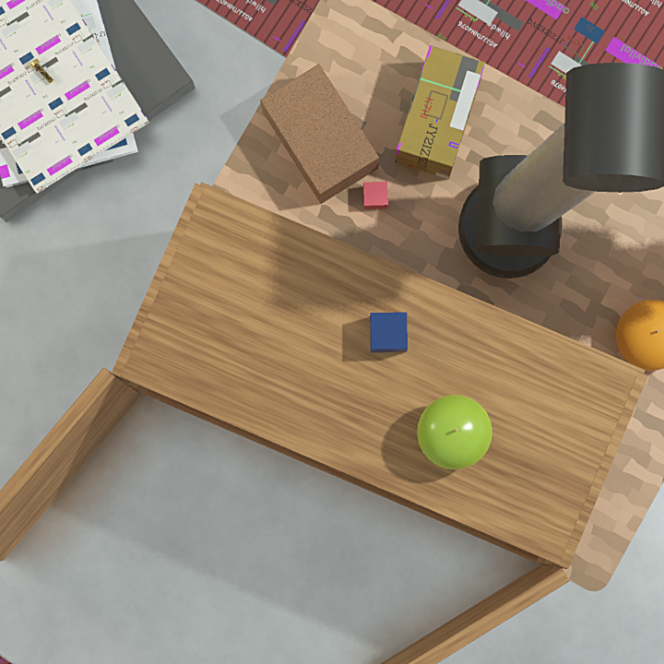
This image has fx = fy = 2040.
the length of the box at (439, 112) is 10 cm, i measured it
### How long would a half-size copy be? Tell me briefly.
Going by the figure you gave, it's 5 cm.

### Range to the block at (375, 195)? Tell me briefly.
In camera coordinates, the block at (375, 195) has a depth of 171 cm.

